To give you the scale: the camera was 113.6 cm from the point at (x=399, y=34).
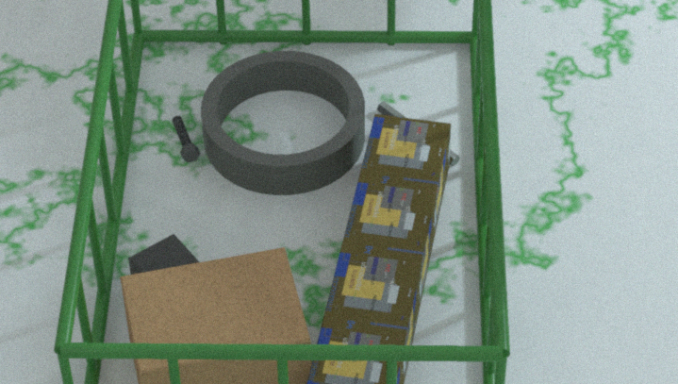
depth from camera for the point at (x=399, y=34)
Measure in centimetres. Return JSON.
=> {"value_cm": 113.6}
